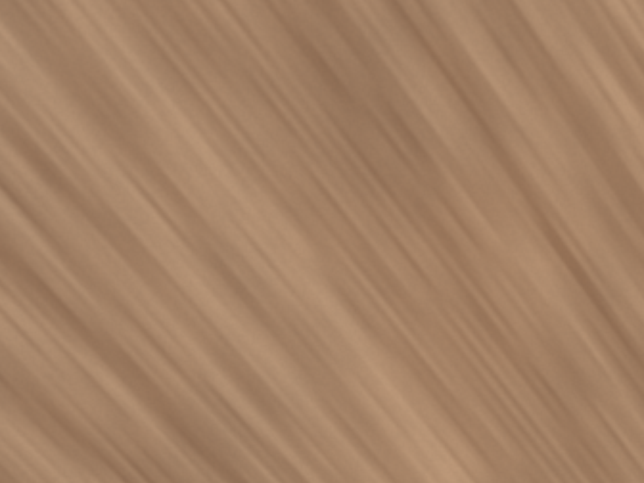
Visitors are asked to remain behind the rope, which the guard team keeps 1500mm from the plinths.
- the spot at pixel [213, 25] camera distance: 162mm.
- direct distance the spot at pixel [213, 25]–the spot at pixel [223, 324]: 64mm.
